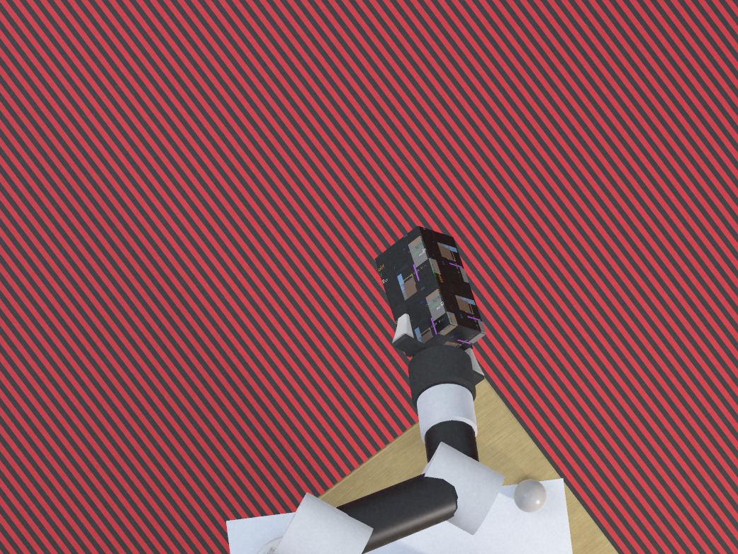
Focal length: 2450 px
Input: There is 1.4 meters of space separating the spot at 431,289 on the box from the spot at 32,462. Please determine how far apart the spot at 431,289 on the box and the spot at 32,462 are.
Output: 1.4 meters
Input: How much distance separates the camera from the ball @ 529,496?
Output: Approximately 3.53 meters
